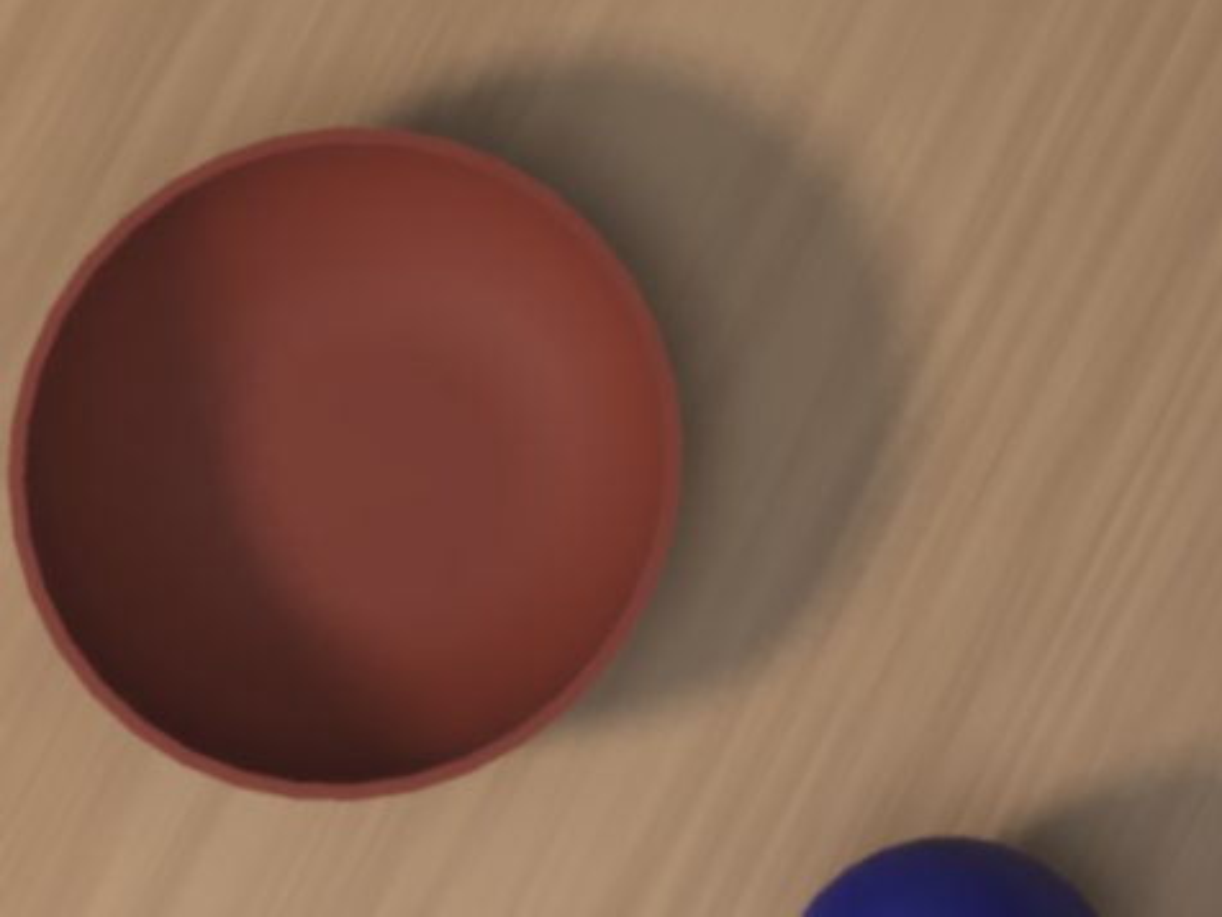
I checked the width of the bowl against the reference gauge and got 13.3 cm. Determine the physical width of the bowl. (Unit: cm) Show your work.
Physical size = 13.3 cm (from the question)
No estimate is needed, so the answer is 13.3 cm.
